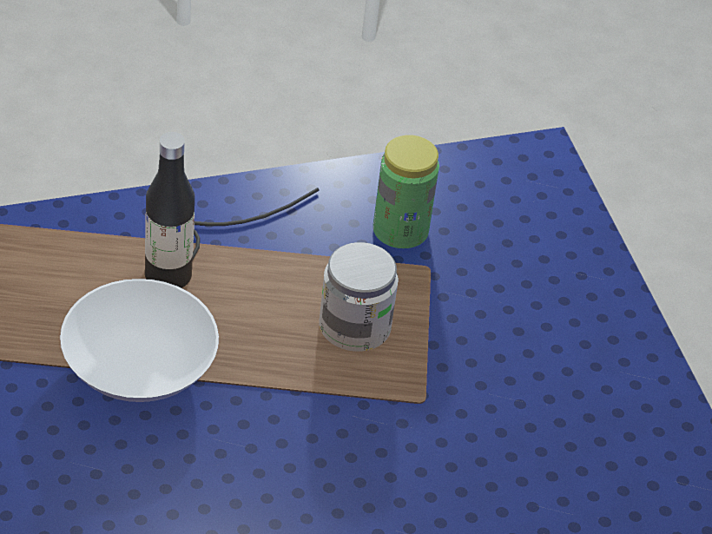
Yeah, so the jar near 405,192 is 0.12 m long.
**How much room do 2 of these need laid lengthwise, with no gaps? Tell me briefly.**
That would be 0.24 m.

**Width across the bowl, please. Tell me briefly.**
0.15 m

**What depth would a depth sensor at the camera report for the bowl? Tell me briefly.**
The camera is 1.99 m from the bowl.

